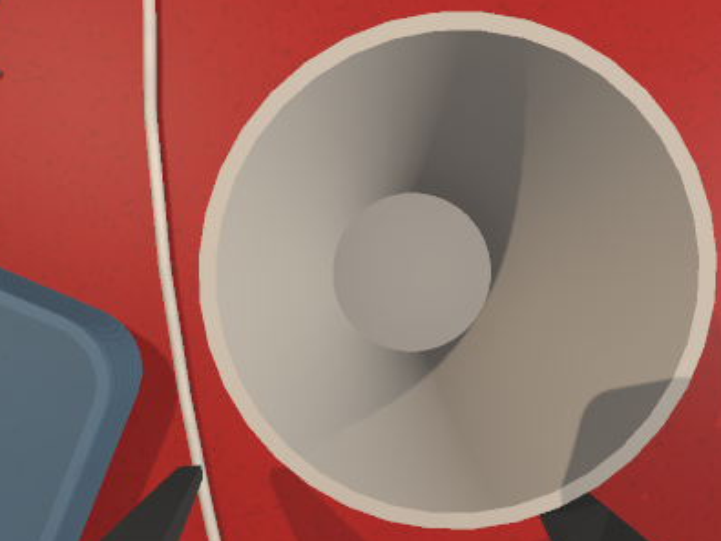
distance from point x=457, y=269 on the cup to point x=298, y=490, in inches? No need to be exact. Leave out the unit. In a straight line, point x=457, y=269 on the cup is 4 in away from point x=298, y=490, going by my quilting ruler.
4
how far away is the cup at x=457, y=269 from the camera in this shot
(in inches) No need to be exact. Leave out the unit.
7
